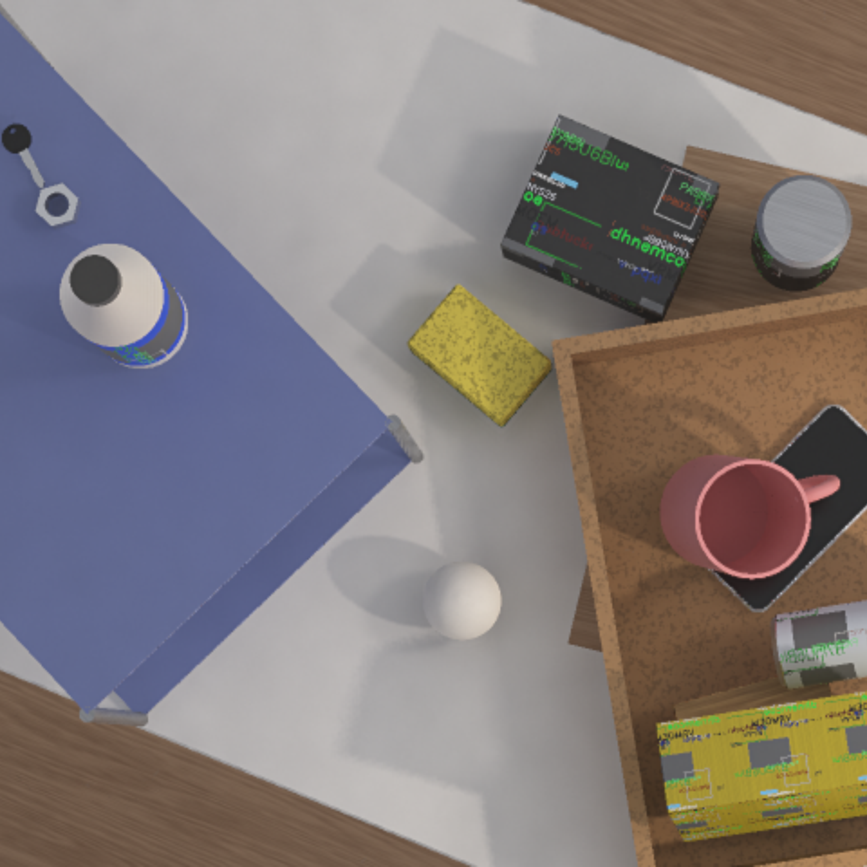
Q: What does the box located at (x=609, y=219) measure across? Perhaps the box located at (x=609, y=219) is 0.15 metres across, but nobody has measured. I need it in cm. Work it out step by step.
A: Distance ~ 235.7 cm
Edges: (528, 184), (691, 254)
Size in pixels = sqrt((691 - 528)**2 + (254 - 184)**2) = 177 px
Focal length ~ 3290 px
Physical size = distance * size in pixels / focal length = 235.7 * 177 / 3290 = 12.7 cm
